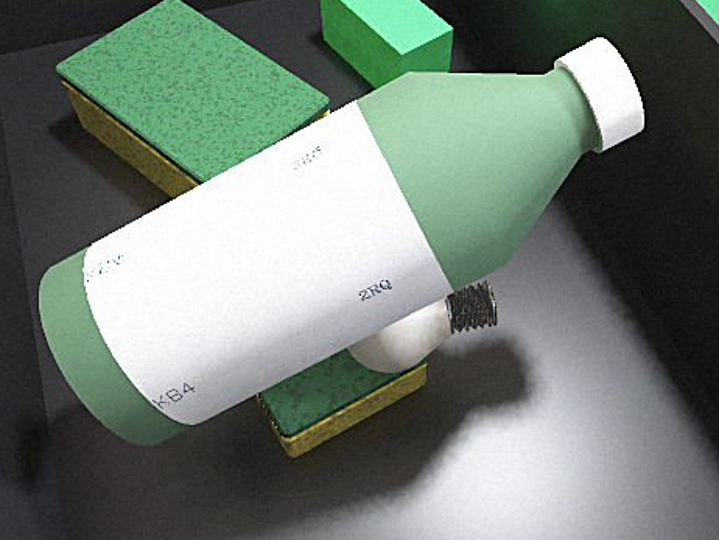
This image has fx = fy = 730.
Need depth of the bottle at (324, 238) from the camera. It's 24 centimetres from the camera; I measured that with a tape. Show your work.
Depth ≈ 24.0 cm (as stated)
Answer: 24.0 cm
